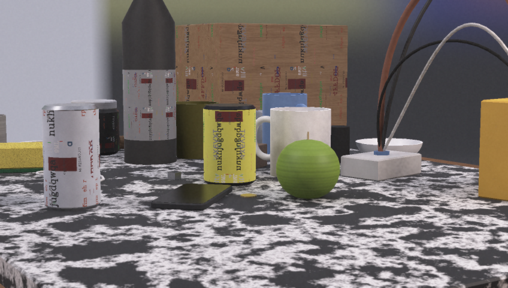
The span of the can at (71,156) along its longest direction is 12.5 cm.
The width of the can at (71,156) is 6.4 cm.
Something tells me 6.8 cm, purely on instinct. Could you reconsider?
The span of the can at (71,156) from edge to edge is 6.4 cm.
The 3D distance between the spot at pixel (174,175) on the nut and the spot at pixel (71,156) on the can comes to 25.9 cm.
